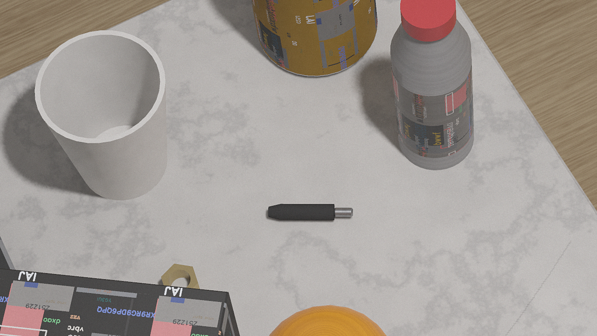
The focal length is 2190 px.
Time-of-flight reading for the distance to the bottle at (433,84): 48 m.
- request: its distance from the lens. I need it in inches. Roughly 48 in. The 48 m figure must have the wrong number or unit.
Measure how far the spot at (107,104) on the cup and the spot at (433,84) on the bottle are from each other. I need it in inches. Just about 8 in.
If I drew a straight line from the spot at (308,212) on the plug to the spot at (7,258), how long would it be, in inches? About 7 in apart.
